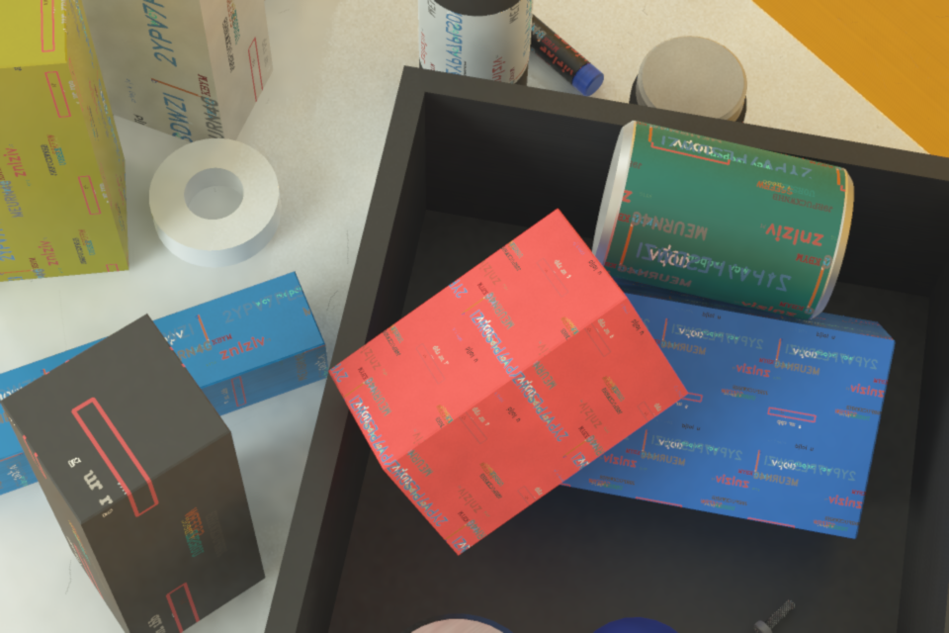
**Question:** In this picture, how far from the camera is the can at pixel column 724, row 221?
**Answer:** It's roughly 906 mm from the lens.

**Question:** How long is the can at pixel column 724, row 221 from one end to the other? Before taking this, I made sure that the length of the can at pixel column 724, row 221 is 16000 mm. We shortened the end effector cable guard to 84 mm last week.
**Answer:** About 112 mm, going by the photo. Is 16000 mm a typo?

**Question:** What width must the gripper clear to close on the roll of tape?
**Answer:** Around 68 mm across.

